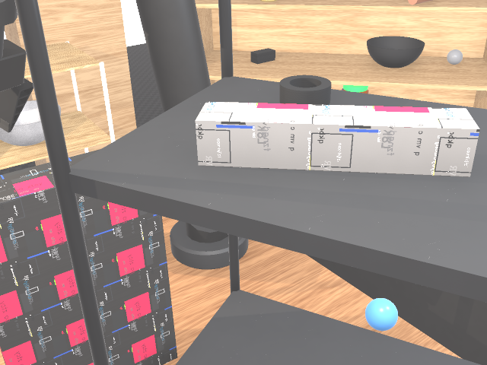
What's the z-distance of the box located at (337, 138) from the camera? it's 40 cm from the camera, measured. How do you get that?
Distance ~ 40.0 cm (as stated)
There's nothing to calculate: the depth is 40.0 cm.
